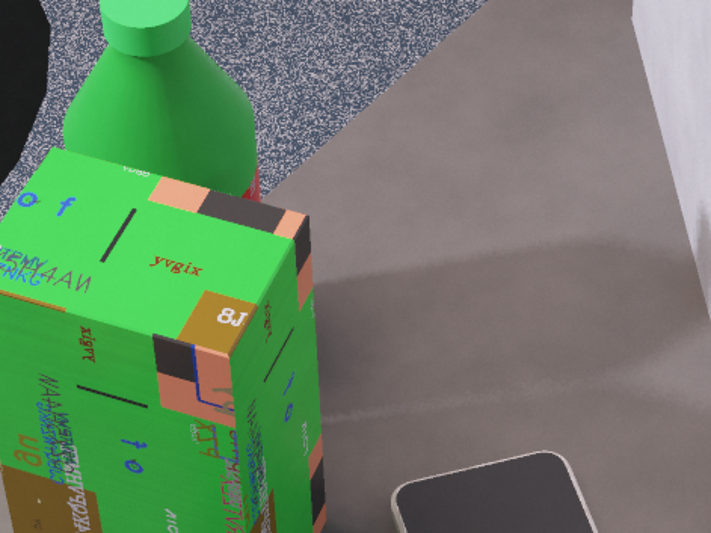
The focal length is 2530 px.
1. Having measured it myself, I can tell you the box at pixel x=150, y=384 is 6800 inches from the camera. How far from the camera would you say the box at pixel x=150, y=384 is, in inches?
I think there's been a mix-up: it looks like 31.9 inches, not 6800 inches.
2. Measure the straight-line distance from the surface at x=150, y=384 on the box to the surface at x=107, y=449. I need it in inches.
I get 1.8 inches.
